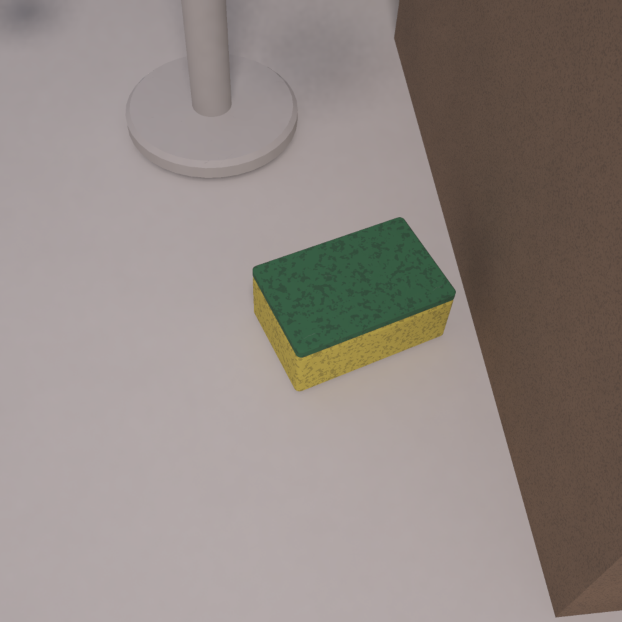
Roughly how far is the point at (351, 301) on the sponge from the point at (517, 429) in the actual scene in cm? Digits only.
9.7
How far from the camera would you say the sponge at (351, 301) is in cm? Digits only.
37.8
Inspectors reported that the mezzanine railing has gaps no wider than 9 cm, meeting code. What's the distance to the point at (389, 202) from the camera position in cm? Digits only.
46.9
